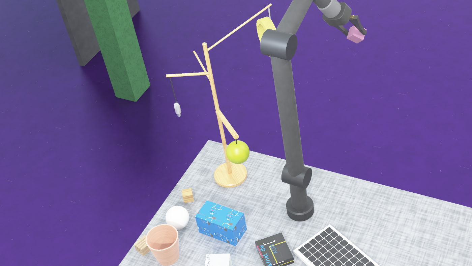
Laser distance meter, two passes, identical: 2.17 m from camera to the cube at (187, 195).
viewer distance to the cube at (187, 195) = 2.17 m
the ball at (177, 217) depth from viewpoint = 2.06 m
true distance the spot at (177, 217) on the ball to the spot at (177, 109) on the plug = 0.34 m
